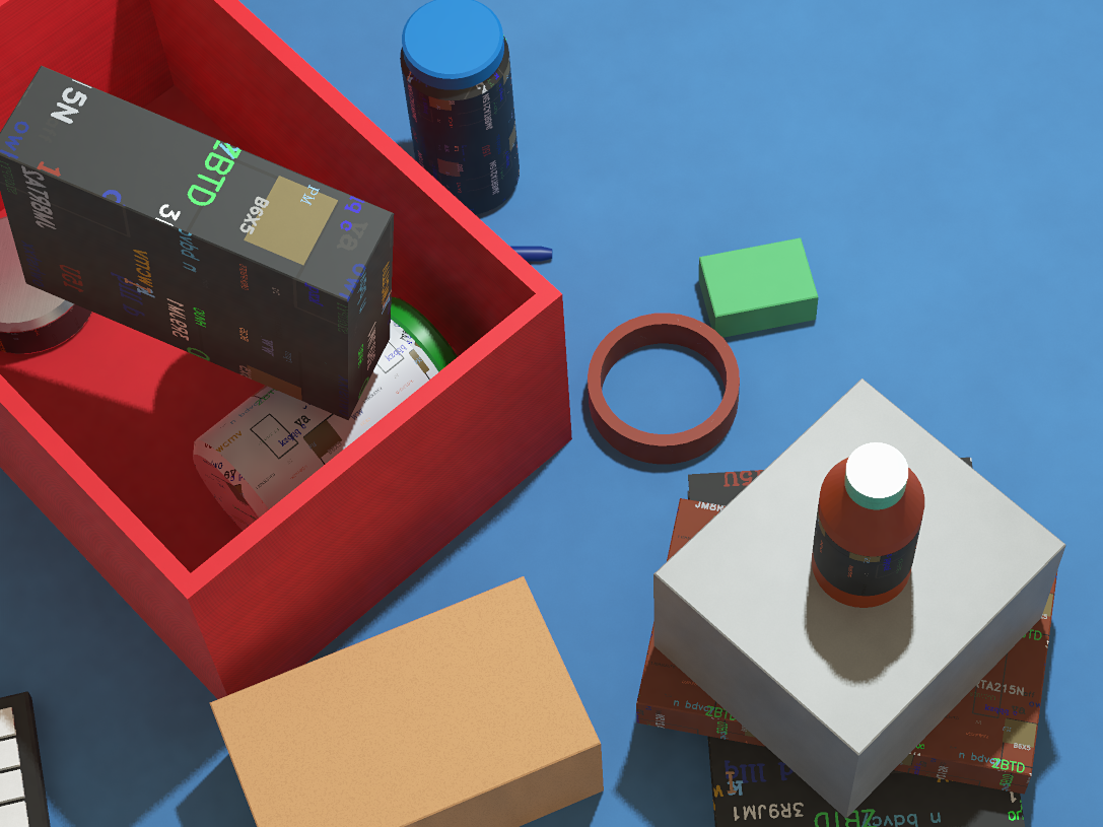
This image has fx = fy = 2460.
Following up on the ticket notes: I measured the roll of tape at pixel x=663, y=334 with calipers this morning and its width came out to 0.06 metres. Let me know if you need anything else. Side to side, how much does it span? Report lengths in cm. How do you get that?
True size = 6.0 cm (from the question)
No estimate is needed, so the answer is 6.0 cm.
